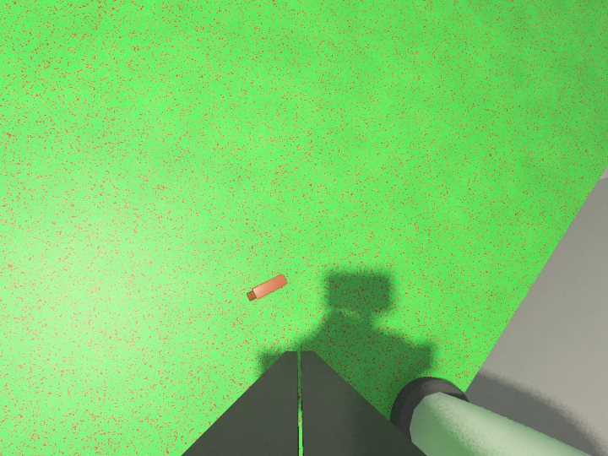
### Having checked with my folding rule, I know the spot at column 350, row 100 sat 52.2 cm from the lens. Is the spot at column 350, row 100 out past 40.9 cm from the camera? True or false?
true

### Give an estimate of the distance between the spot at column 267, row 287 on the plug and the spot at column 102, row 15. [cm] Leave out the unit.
36.6

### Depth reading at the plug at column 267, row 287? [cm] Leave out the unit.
43.6

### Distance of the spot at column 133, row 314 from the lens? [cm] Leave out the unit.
39.6

